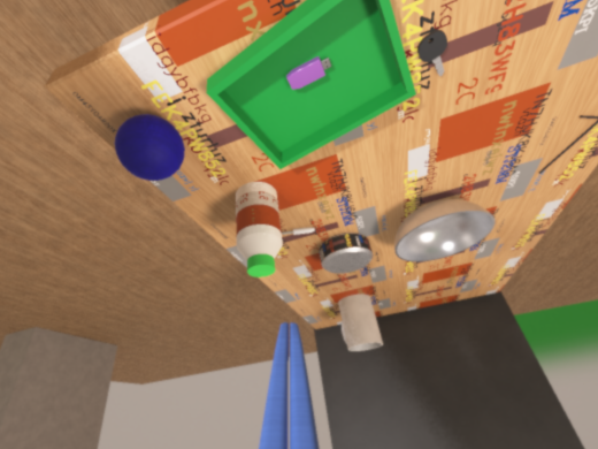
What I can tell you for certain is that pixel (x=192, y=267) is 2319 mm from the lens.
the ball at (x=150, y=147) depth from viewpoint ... 281 mm
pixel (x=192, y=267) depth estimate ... 2319 mm
